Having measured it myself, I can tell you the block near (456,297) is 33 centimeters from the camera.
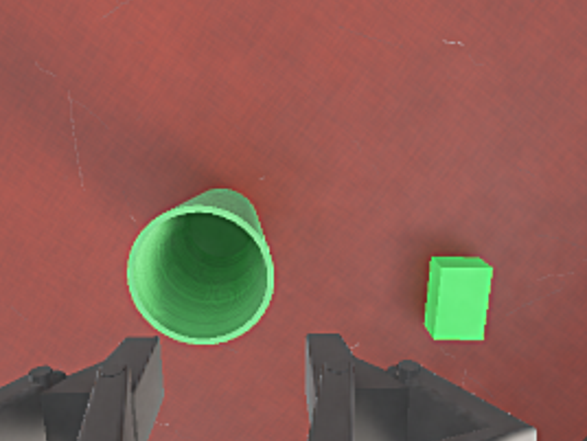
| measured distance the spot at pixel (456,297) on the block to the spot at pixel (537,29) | 16 centimeters |
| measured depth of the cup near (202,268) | 31 centimeters |
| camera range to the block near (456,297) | 33 centimeters |
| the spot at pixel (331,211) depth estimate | 34 centimeters |
